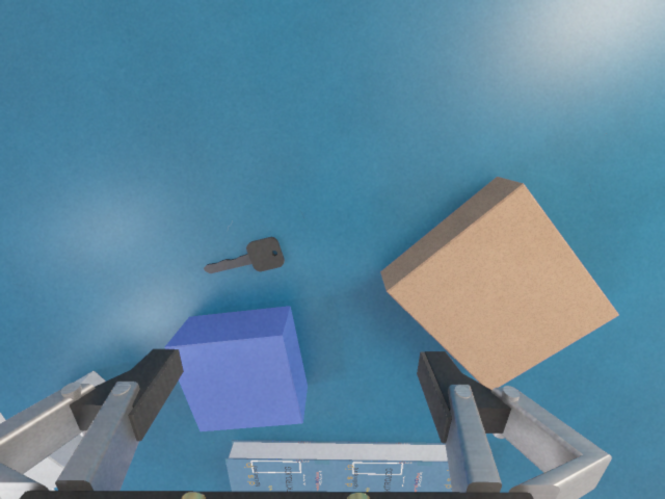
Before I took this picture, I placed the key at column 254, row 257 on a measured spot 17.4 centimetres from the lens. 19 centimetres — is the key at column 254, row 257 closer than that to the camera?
Yes
